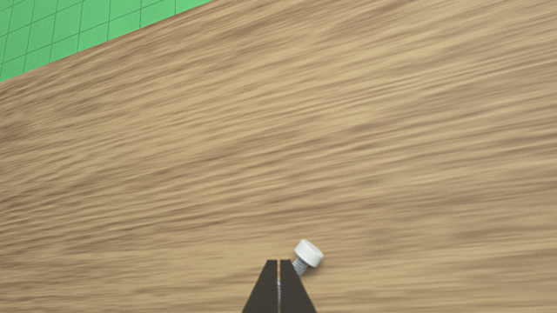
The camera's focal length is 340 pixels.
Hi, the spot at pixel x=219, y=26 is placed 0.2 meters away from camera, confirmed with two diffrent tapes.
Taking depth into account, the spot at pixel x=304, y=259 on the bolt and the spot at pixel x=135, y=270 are 0.097 meters apart.
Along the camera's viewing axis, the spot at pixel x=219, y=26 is 0.2 meters out.
